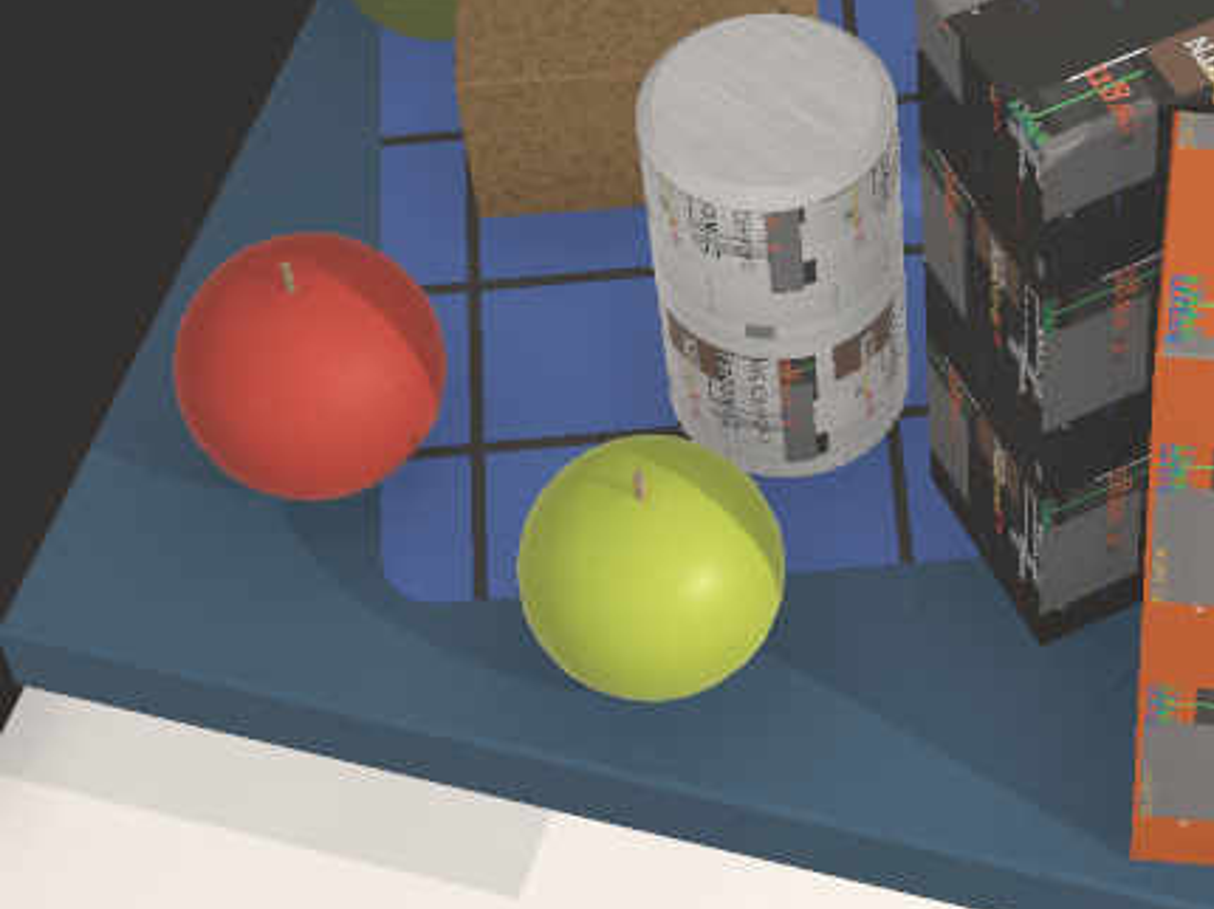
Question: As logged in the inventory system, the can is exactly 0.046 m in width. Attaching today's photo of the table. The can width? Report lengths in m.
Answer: 0.046 m

